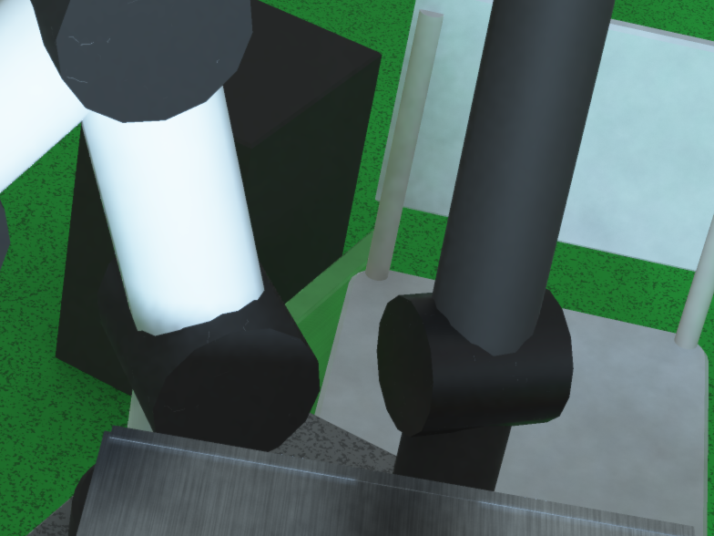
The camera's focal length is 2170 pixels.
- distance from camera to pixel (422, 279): 2.62 m
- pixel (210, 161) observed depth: 1.24 m
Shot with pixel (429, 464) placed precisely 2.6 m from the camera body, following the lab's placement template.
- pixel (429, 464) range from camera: 2.6 m
